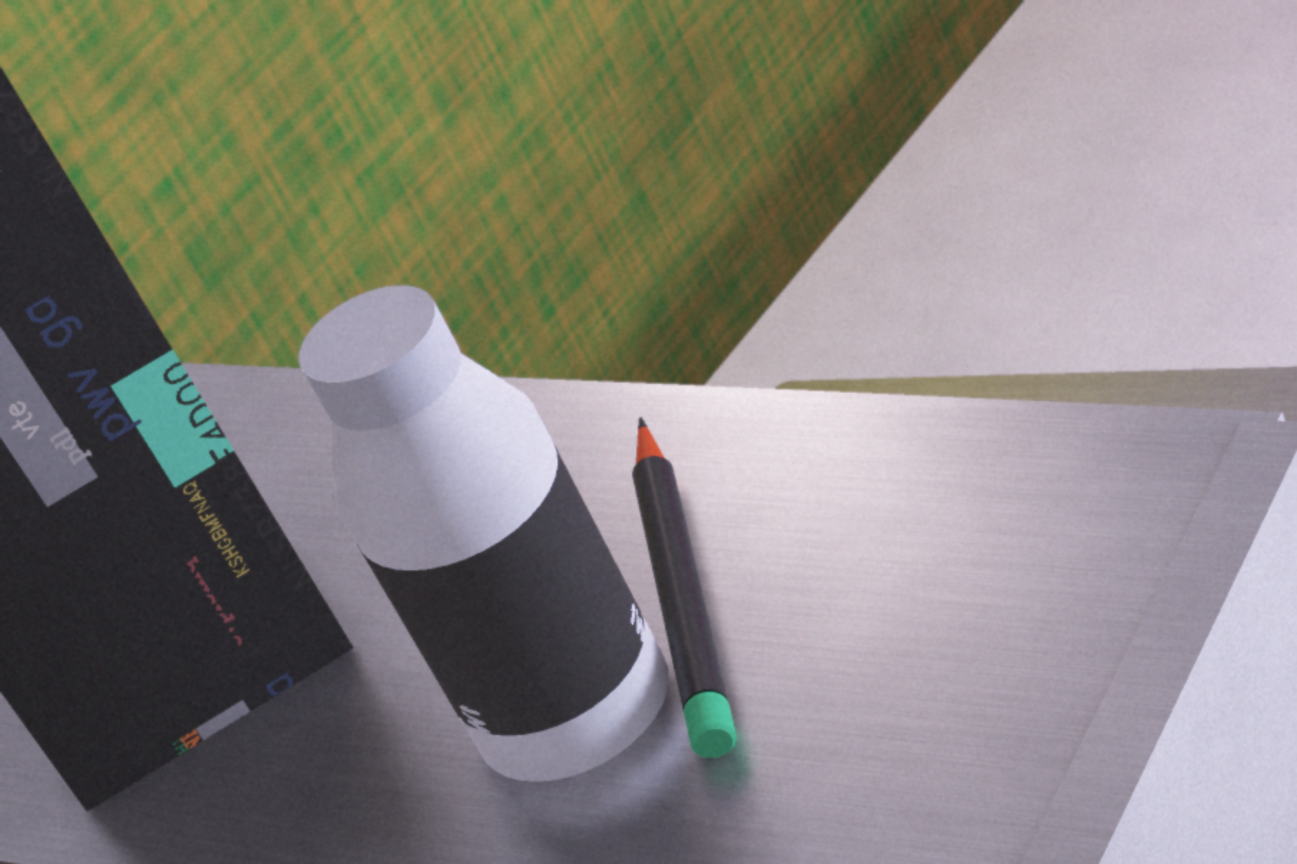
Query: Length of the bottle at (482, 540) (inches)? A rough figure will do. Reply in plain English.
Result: The overall length of the bottle at (482, 540) works out to 5 inches.
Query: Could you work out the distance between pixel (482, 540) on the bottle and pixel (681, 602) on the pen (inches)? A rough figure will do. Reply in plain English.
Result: Between pixel (482, 540) on the bottle and pixel (681, 602) on the pen, the distance is 3 inches.
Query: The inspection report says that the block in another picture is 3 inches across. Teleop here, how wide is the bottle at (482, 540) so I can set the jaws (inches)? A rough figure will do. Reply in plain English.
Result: The physical width of the bottle at (482, 540) comes out to 2 inches.
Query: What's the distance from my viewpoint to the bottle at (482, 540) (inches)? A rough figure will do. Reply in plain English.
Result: The distance from the camera to the bottle at (482, 540) is 26 inches.
